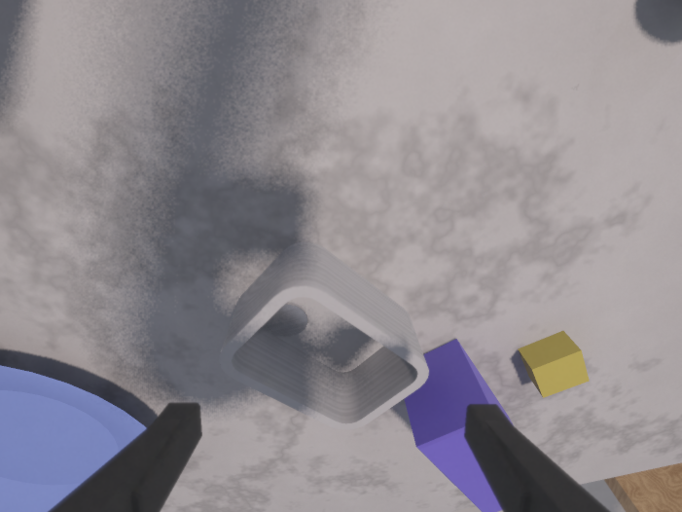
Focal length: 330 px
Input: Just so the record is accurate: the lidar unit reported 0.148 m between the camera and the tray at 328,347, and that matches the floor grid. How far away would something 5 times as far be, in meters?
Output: 0.74 m
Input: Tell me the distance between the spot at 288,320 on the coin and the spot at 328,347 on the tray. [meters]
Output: 0.024 m
